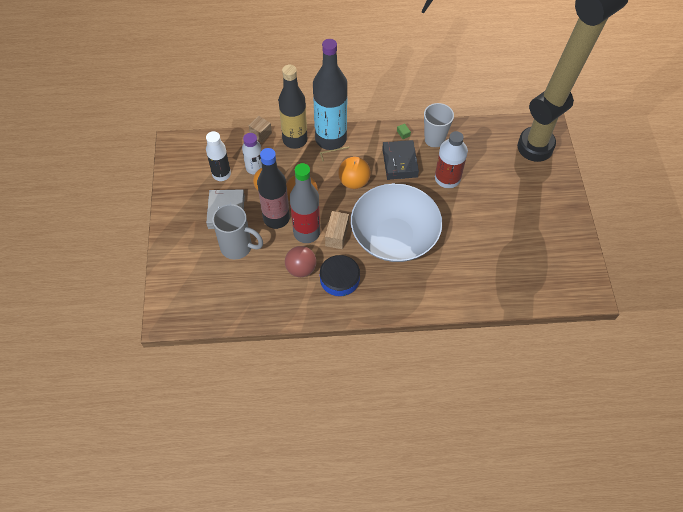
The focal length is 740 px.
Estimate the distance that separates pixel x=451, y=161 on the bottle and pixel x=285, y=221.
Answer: 1.3 ft
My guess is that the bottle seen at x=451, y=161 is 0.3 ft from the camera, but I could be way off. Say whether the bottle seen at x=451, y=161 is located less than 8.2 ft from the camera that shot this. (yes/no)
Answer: yes
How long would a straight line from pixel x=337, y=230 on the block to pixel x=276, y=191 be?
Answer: 0.5 ft
